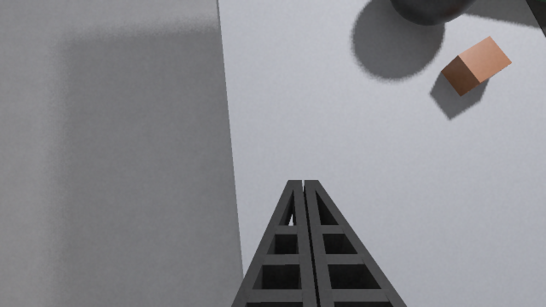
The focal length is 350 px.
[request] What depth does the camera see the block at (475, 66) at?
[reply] around 244 mm
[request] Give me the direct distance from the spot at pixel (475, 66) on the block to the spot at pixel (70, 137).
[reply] around 1248 mm
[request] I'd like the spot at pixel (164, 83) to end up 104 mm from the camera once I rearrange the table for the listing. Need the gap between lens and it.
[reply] around 1232 mm
